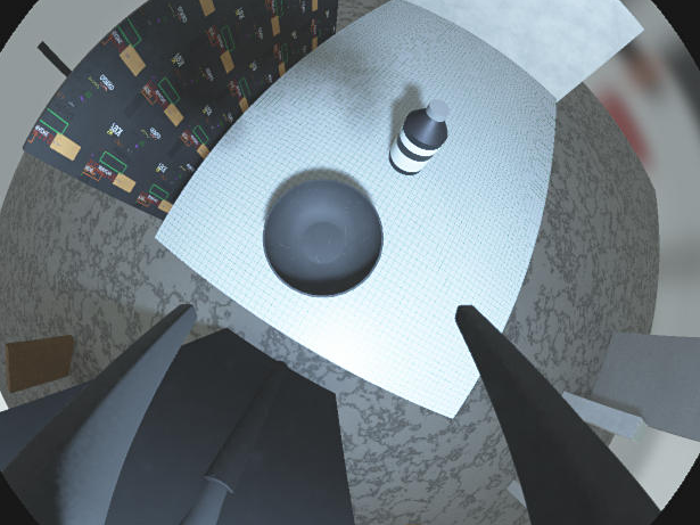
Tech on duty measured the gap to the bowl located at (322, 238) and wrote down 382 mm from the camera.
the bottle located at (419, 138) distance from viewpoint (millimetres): 305
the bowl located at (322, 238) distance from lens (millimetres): 382
